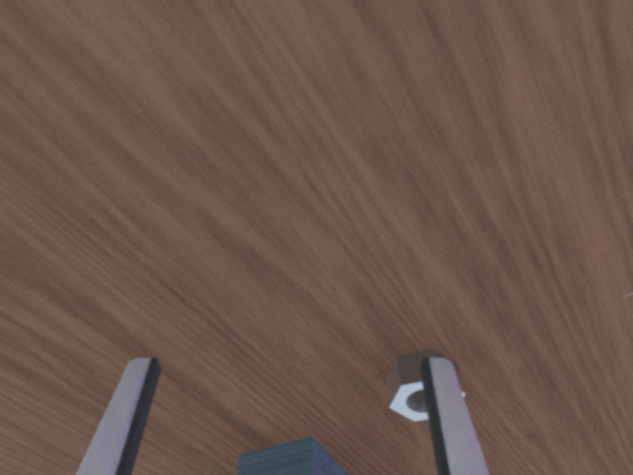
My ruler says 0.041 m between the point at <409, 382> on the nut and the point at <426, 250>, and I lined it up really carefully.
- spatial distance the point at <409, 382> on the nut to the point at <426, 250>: 0.041 m
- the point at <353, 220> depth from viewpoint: 0.116 m
